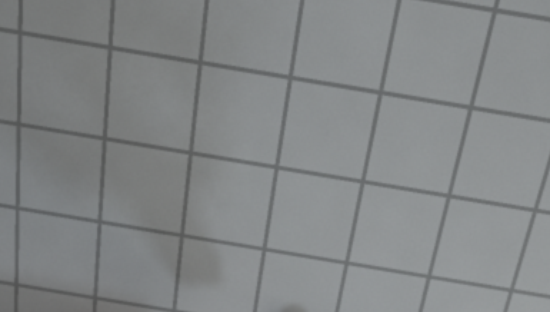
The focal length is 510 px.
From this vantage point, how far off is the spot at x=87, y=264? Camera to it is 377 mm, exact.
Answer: 377 mm
